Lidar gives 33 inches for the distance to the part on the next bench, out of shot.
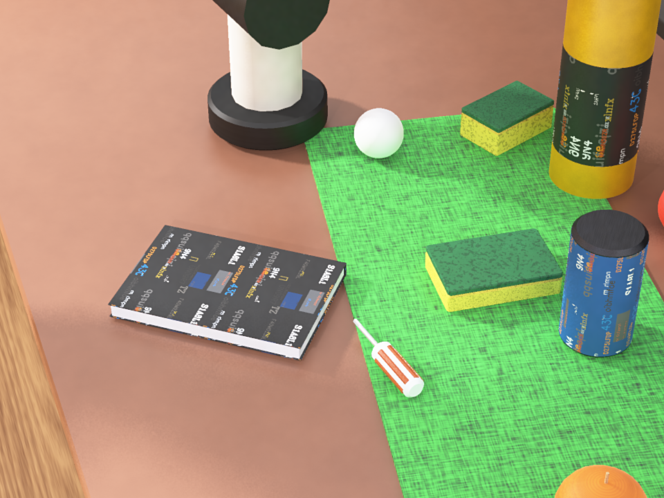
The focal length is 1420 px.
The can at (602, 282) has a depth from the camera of 48 inches.
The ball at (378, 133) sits 58 inches from the camera.
